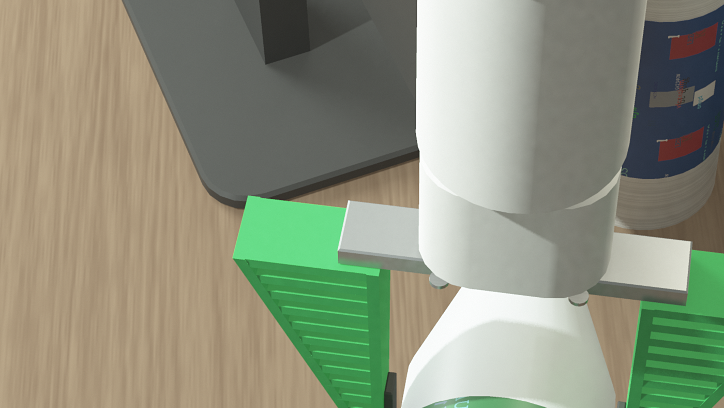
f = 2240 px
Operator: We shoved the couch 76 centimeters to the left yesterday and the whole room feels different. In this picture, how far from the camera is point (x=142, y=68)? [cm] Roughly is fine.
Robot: 118
